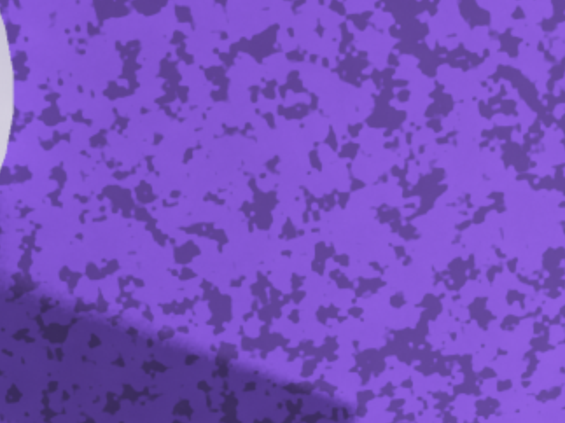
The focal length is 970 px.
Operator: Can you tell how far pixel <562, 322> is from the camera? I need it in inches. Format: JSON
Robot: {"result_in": 5.4}
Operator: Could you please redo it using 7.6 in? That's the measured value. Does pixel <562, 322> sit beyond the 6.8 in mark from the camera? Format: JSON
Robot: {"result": true}
